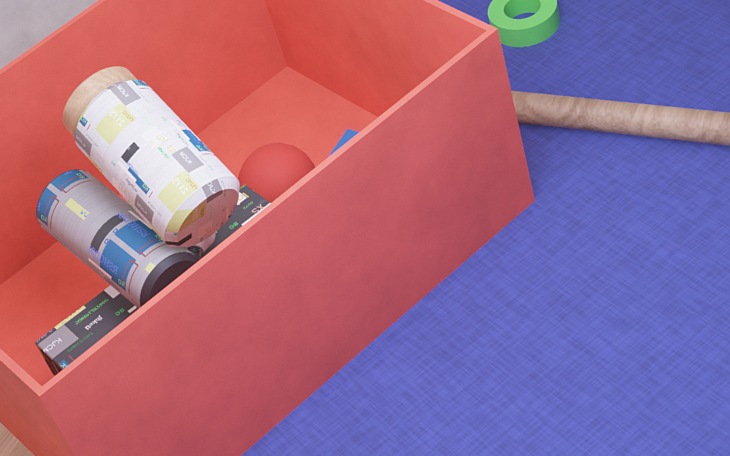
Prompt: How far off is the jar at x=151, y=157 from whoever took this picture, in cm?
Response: ~104.8 cm

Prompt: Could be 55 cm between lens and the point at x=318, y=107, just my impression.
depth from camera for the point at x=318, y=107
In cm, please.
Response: ~133.4 cm

